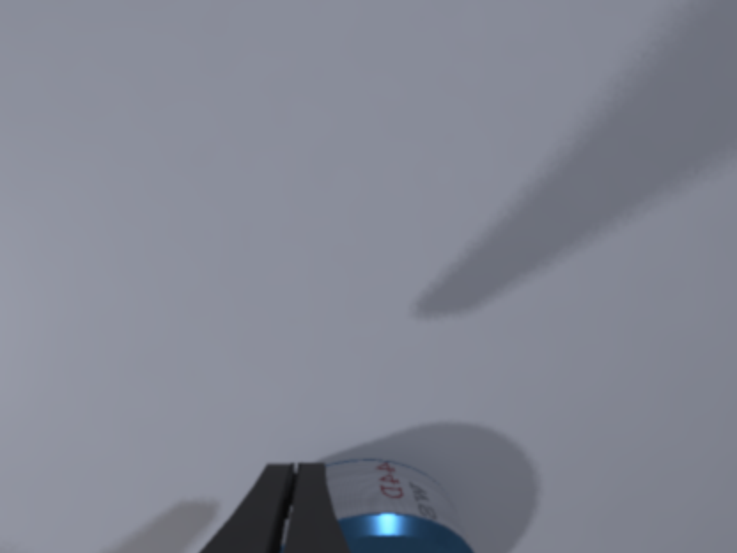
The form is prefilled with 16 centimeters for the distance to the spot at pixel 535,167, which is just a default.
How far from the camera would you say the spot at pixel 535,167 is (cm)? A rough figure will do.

17

